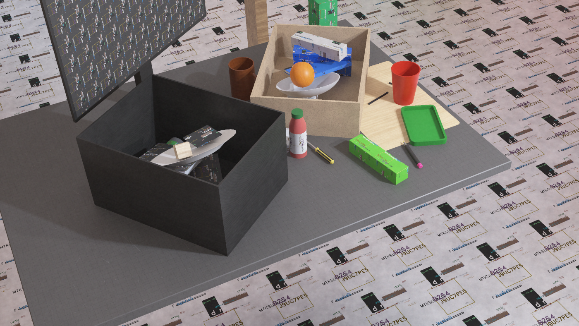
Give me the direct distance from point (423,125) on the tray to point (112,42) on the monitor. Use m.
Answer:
0.88
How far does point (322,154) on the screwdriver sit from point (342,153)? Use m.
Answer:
0.06
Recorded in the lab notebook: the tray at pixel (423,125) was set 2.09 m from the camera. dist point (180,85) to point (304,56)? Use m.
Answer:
0.48
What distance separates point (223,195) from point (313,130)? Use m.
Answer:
0.51
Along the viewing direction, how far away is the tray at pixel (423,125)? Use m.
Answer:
2.09
